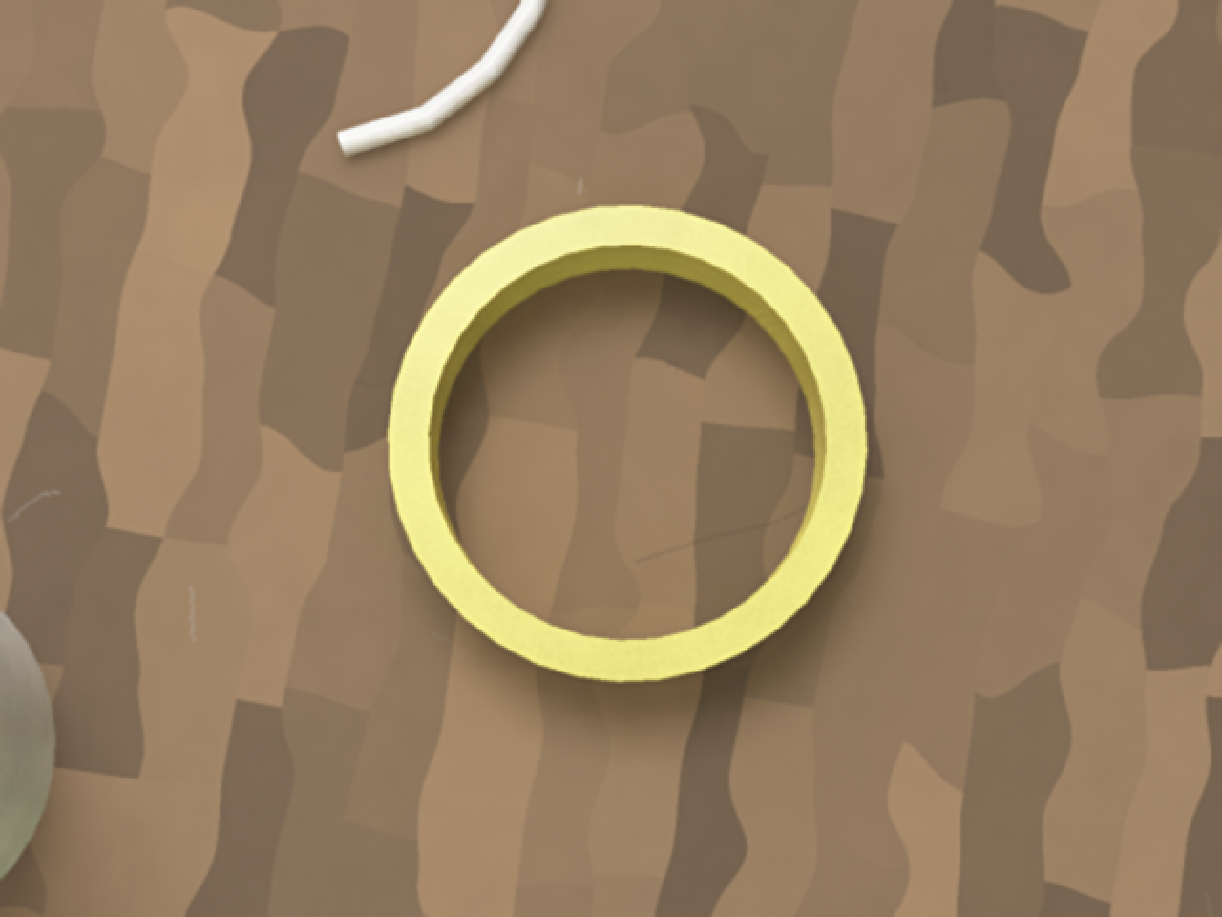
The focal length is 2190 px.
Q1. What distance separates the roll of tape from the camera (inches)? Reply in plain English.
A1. It's roughly 16.8 inches from the lens.

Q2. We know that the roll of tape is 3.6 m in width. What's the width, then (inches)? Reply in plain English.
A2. I think there's been a mix-up: it looks like 3.6 inches, not 3.6 m.

